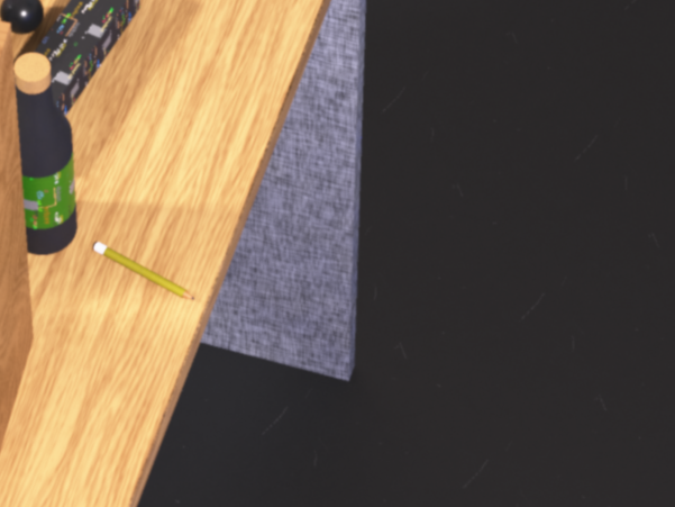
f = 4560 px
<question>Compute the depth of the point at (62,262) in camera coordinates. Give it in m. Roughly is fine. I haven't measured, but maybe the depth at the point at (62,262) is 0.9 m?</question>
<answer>3.9 m</answer>
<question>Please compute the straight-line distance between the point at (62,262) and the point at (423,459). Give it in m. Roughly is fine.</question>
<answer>0.9 m</answer>
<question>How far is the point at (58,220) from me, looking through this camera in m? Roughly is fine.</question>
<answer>3.9 m</answer>
